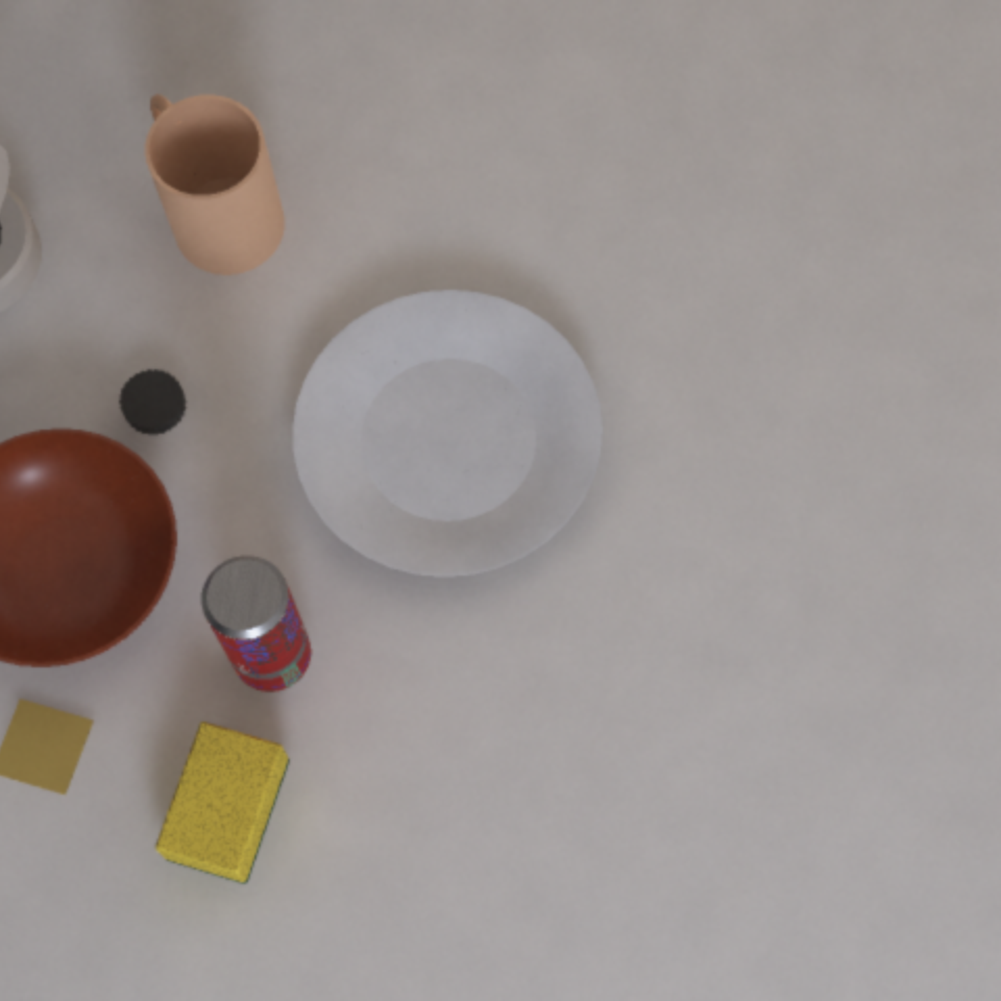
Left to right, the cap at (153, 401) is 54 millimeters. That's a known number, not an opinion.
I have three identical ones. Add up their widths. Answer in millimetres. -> 162 millimeters
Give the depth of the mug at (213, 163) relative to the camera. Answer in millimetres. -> 1622 millimeters
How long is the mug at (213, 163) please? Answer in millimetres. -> 146 millimeters
